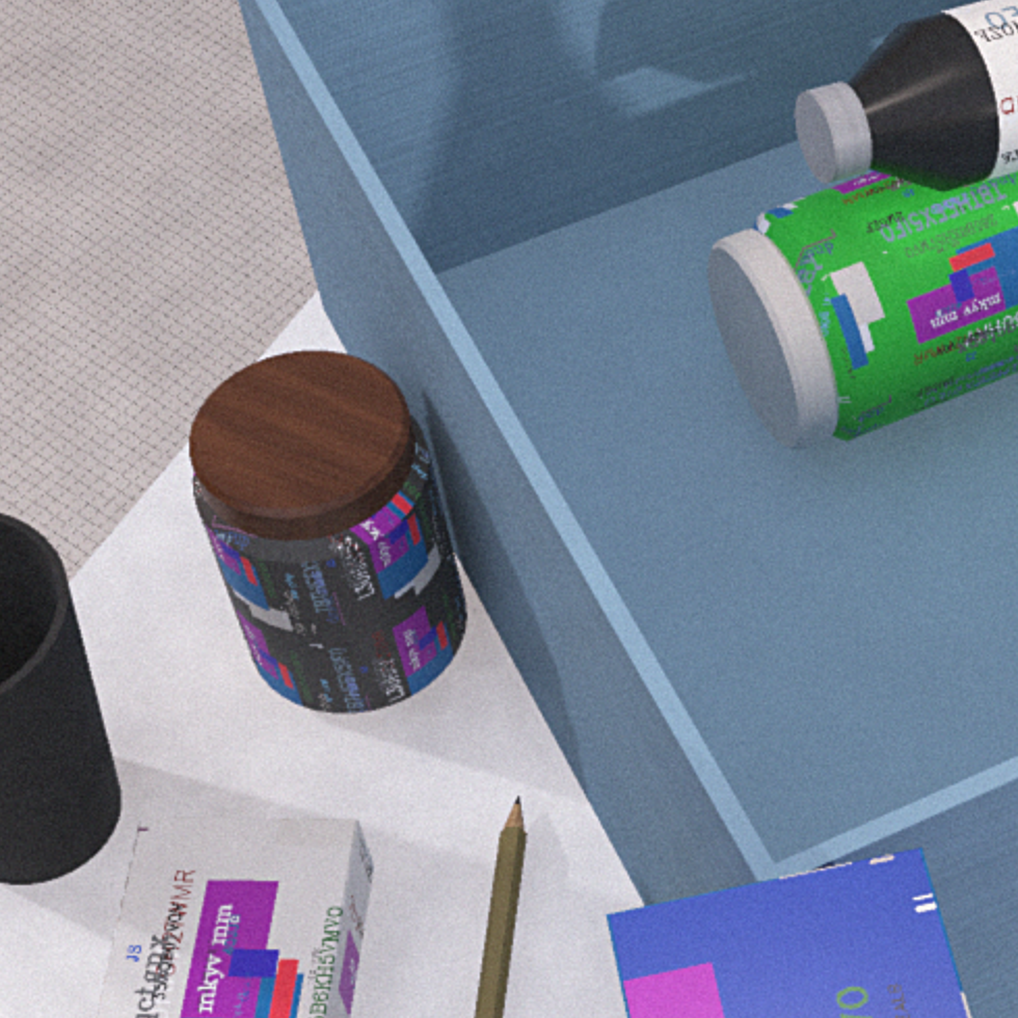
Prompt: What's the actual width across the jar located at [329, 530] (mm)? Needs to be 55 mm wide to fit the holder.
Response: The width of the jar located at [329, 530] is 72 mm.

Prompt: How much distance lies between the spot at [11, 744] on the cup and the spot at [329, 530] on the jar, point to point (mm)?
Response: Between the spot at [11, 744] on the cup and the spot at [329, 530] on the jar, the distance is 112 mm.

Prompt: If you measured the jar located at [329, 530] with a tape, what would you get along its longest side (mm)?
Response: The true length of the jar located at [329, 530], not its pixel size, is 120 mm.

